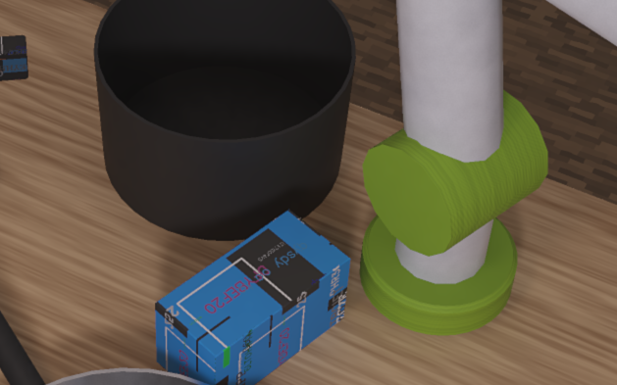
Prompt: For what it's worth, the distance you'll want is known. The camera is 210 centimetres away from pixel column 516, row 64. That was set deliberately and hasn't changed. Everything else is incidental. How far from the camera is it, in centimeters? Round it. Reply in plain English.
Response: The answer is 210 centimetres.

